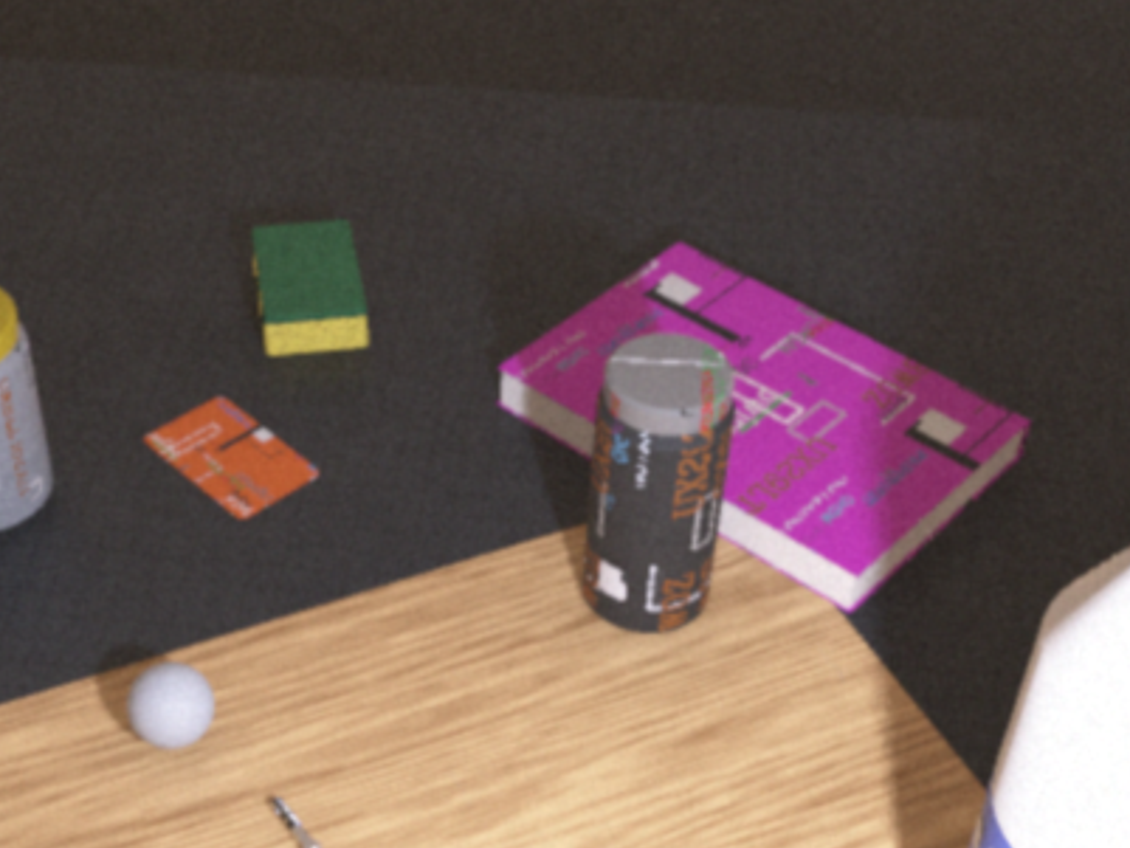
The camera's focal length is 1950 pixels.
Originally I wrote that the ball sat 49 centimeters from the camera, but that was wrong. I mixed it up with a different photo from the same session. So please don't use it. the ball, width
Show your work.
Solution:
Depth ~ 87.7 cm
Opposite edges: (128, 705), (212, 705)
Span in the image = 212 - 128 = 84 px
Actual span = depth * span in the image / focal length = 87.7 * 84 / 1950 = 3.8 cm
